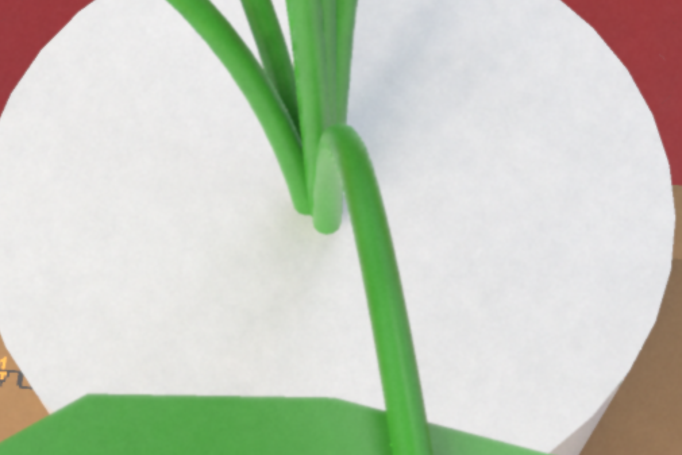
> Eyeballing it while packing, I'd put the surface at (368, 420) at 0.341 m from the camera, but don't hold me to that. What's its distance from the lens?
0.275 m.
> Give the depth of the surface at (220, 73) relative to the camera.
0.391 m.
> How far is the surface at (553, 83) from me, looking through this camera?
0.39 m.
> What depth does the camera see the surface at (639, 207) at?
0.38 m.
